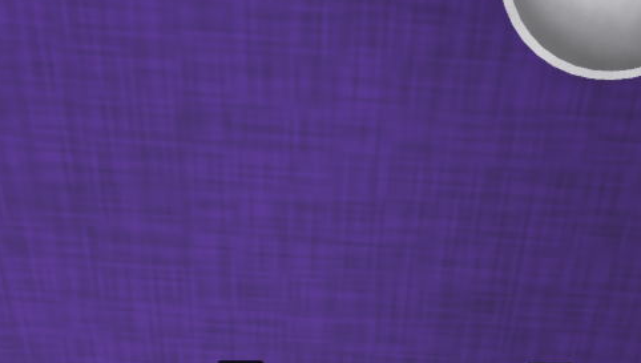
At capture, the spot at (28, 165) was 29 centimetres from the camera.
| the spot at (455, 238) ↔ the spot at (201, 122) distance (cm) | 11 |
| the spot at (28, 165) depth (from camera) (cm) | 29 |
